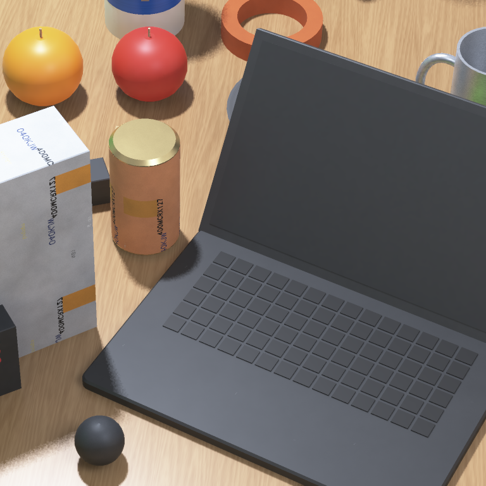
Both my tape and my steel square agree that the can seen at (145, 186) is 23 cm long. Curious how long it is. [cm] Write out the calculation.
Real span = 23.0 cm (your figure)
So the length is 23.0 cm.
